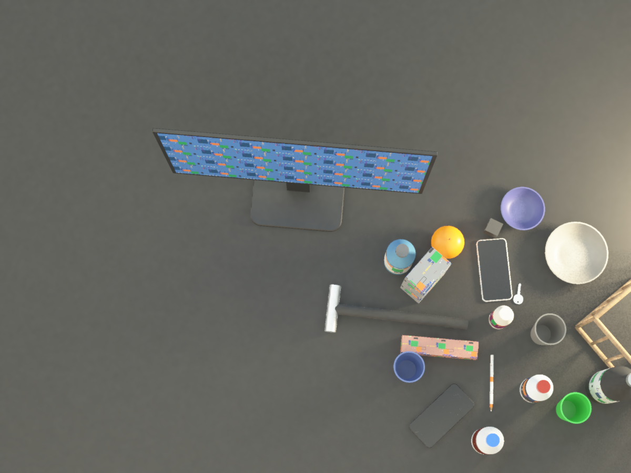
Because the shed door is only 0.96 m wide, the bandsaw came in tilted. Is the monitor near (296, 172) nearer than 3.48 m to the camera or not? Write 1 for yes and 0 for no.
1
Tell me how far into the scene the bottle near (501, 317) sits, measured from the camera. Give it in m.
I'd say 2.72 m.
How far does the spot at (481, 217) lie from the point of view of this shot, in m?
I'd estimate 2.88 m.
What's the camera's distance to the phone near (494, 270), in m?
About 2.85 m from the camera.
